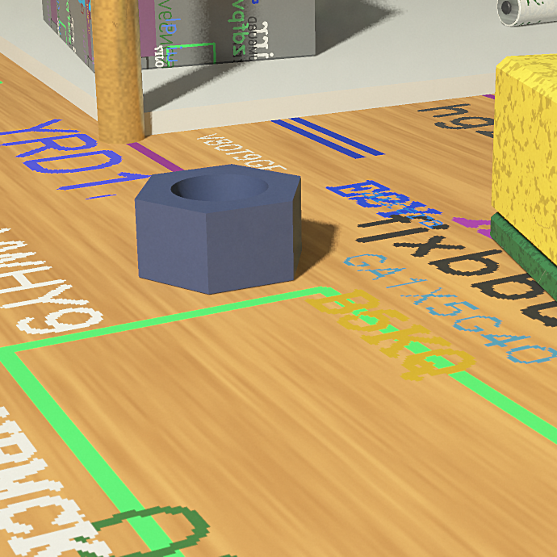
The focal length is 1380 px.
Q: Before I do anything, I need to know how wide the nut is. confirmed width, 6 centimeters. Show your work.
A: True span = 6.0 cm (given)
No estimate is needed, so the answer is 6.0 cm.
